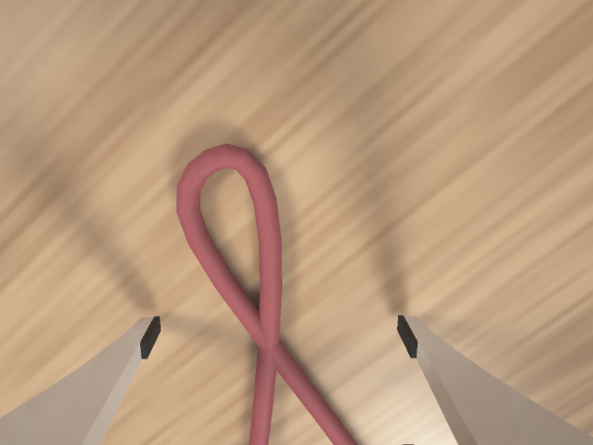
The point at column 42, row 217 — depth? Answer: 12.7 cm
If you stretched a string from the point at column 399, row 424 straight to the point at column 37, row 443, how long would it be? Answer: 10.6 cm
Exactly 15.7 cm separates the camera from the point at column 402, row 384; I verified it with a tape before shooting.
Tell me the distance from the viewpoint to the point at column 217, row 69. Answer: 12.8 cm
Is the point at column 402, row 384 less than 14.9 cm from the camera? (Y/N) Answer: N
